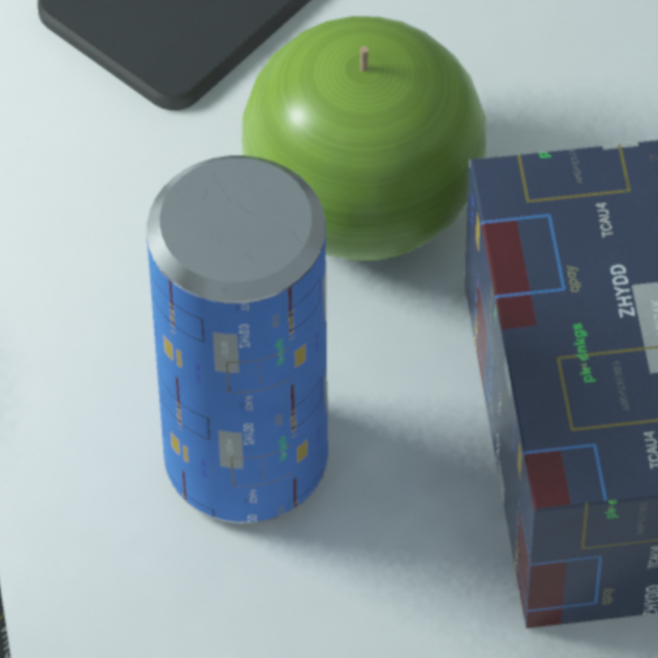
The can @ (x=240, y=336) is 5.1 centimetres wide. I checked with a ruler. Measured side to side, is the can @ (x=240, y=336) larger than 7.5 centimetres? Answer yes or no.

no

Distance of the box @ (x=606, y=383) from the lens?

~113.7 centimetres

